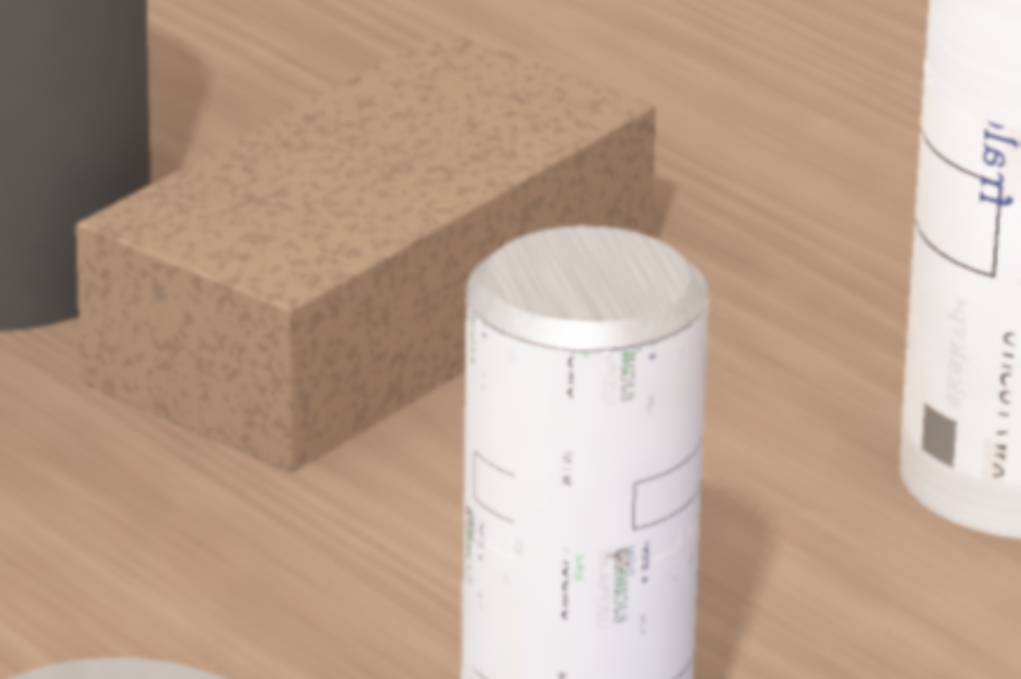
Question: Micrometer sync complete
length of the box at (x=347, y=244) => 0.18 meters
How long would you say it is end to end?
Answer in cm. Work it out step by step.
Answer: Real span ≈ 18.0 cm (given)
Answer: 18.0 cm
